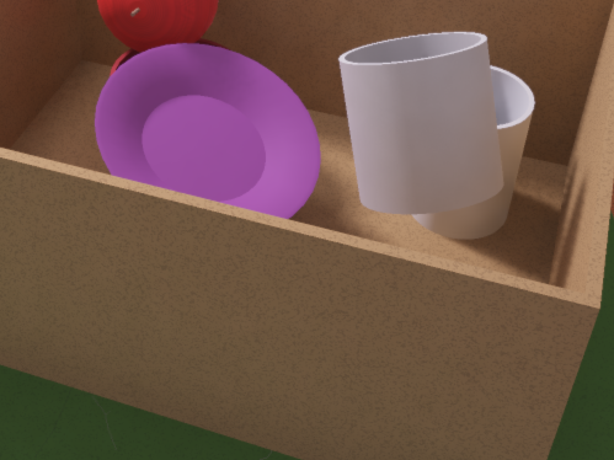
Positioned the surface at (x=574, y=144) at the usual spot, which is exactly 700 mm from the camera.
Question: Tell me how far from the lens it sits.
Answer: 700 mm

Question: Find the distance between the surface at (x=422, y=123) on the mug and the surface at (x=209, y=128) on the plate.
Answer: About 156 mm

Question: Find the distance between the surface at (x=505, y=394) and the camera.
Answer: About 460 mm

